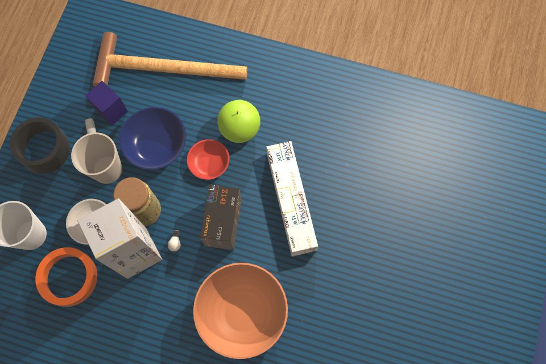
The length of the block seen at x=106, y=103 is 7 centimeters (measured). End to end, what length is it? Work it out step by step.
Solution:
True size ≈ 7.0 cm, as given
Answer: 7.0 cm
